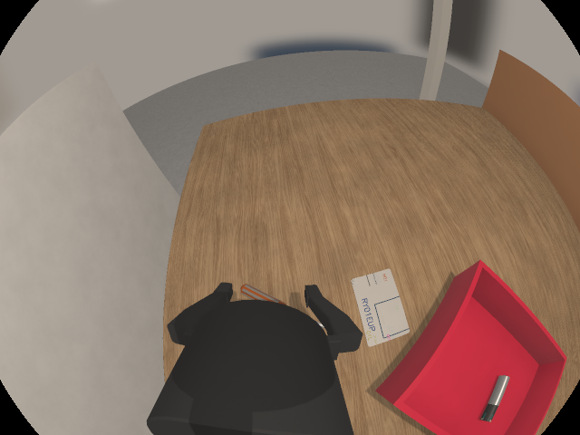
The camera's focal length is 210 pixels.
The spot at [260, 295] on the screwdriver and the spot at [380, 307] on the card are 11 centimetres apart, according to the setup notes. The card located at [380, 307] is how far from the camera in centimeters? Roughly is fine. 16
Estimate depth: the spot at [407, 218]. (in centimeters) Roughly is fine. 21
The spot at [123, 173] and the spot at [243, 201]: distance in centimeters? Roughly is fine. 31
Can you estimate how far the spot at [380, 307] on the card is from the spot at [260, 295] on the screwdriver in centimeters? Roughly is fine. 11
